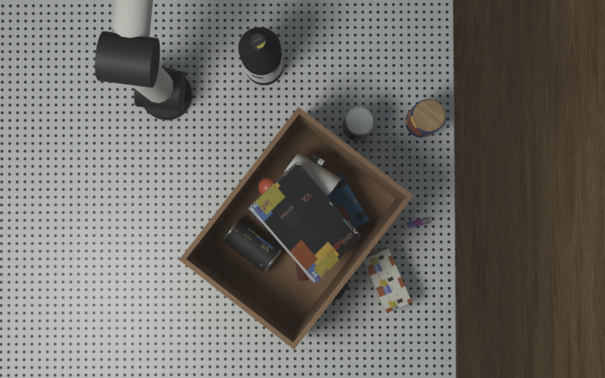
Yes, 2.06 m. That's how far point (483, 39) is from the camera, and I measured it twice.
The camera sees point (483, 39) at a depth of 2.06 m.
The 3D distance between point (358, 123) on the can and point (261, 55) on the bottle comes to 0.21 m.
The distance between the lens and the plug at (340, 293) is 1.57 m.
